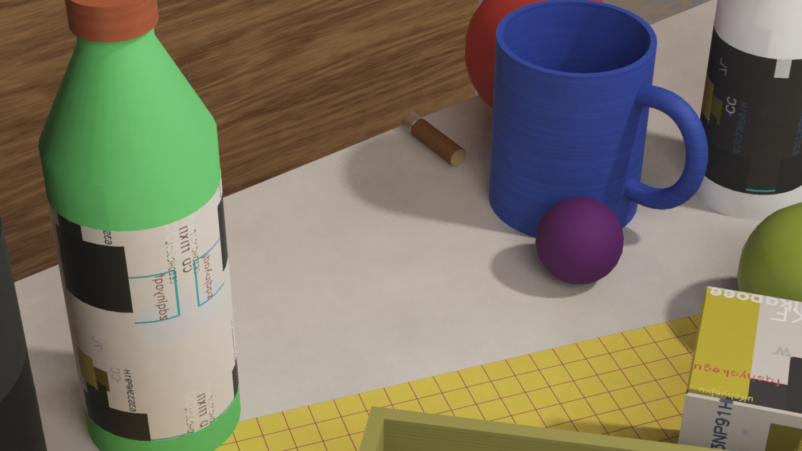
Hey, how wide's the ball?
39 millimetres
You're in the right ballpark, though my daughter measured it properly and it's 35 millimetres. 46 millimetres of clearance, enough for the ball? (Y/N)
Y
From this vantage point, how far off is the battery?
670 millimetres
